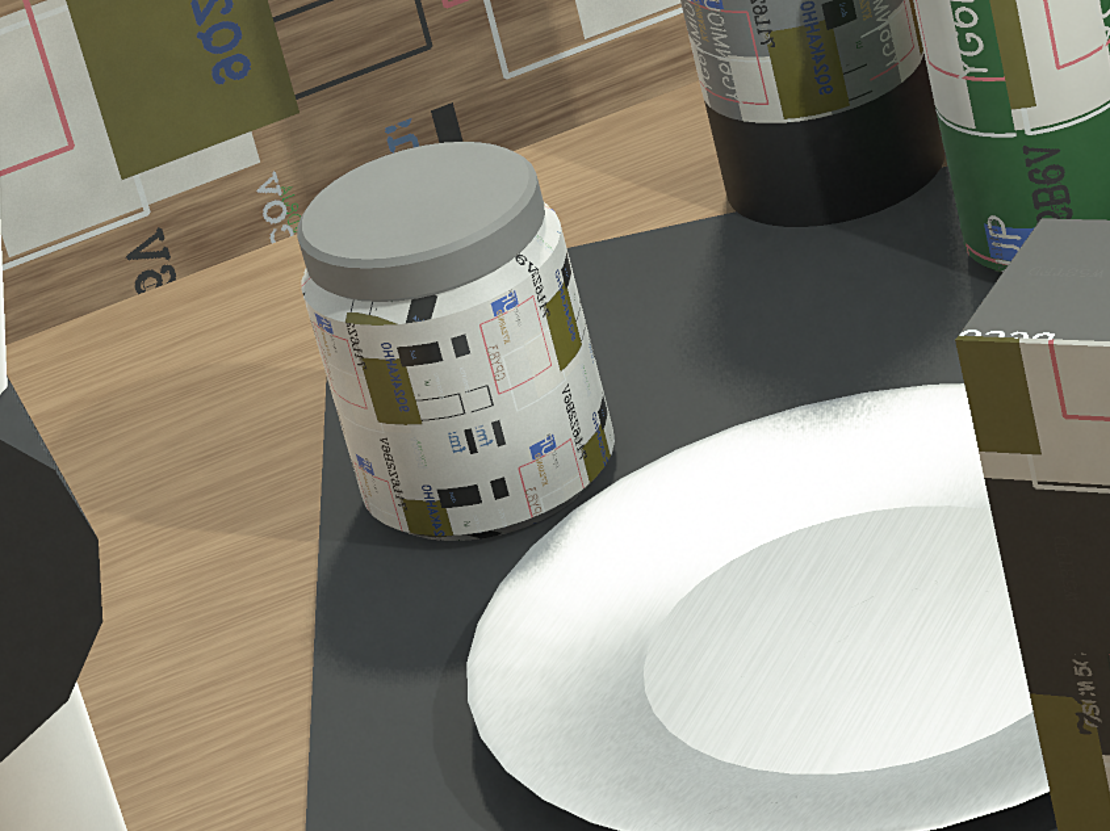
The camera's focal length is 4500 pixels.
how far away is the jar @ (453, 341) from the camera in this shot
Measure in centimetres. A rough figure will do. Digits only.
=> 135
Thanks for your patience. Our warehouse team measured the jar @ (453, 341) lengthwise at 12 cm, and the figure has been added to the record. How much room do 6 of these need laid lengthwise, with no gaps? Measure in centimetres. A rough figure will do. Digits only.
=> 72
